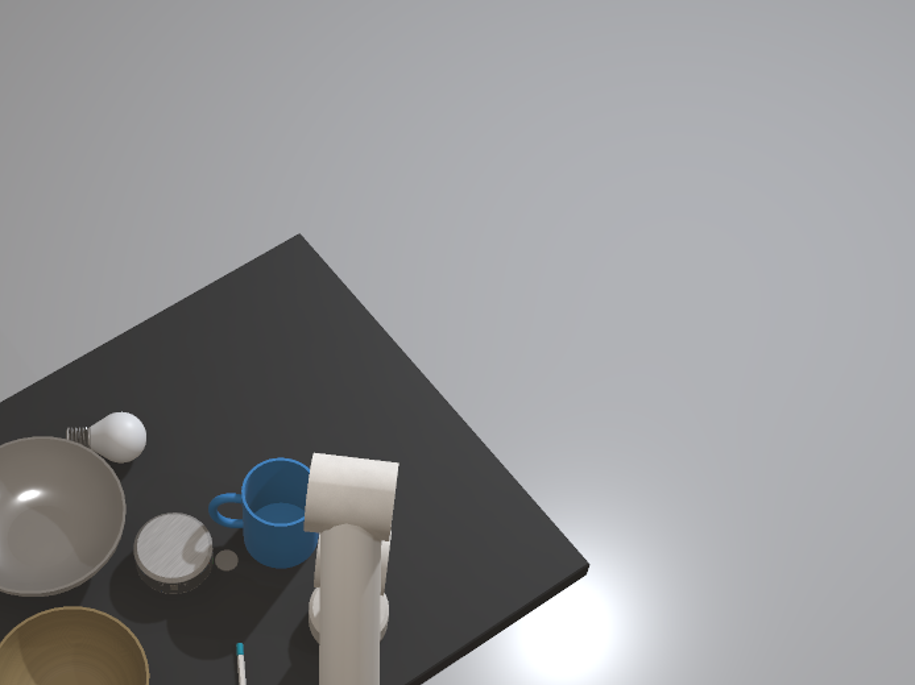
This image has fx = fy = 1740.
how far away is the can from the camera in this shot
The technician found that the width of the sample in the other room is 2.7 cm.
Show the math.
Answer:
Real size ≈ 8.3 cm
Endpoints: (135, 553), (212, 553)
Apparent size = 212 − 135 = 77 px
Depth = focal length × real size ÷ apparent size = 1740 × 8.3 ÷ 77 = 187.6 cm
